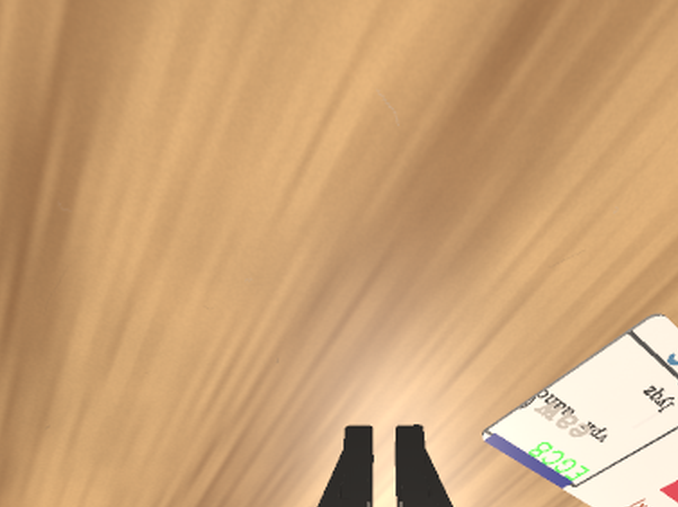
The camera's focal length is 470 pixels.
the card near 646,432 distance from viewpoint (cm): 11.4
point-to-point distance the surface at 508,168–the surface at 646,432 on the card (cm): 8.8
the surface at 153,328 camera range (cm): 10.3
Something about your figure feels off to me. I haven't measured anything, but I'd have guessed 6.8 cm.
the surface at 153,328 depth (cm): 10.3
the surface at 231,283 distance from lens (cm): 9.6
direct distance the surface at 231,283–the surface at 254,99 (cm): 3.6
